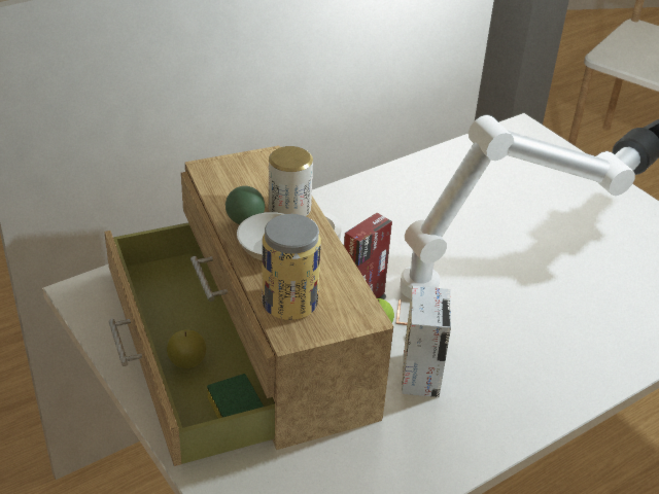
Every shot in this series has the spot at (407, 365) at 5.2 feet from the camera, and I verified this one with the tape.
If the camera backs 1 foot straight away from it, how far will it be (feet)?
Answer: 6.2 feet.
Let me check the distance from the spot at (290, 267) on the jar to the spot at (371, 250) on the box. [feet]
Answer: Roughly 1.2 feet.
